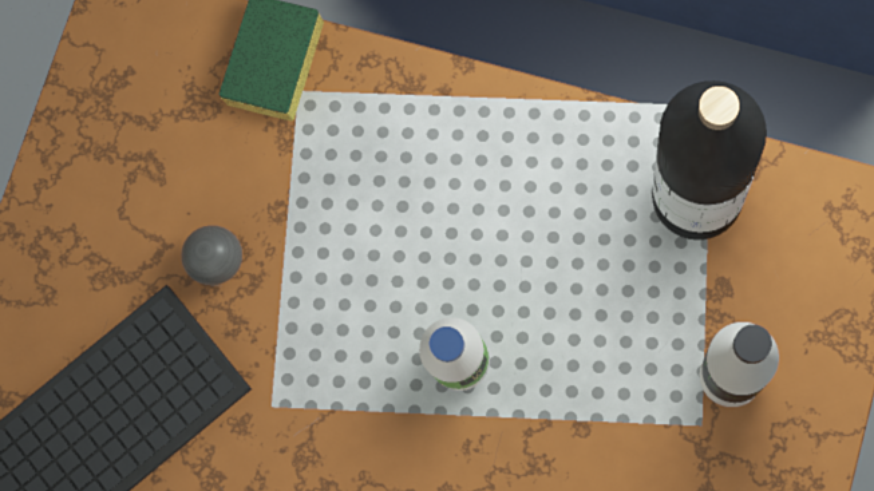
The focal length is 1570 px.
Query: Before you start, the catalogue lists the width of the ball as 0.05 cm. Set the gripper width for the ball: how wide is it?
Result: It looks closer to 0.05 meters, so I'd double-check that 0.05 cm.
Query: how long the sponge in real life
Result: 0.11 meters
